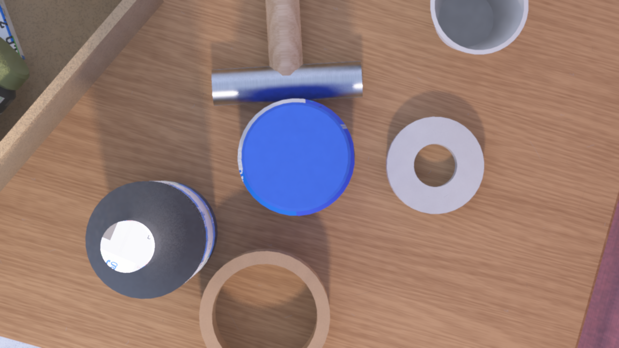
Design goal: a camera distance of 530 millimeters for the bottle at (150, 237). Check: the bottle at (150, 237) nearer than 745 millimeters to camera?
no
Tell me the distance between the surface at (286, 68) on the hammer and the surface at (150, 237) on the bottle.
approximately 306 millimeters
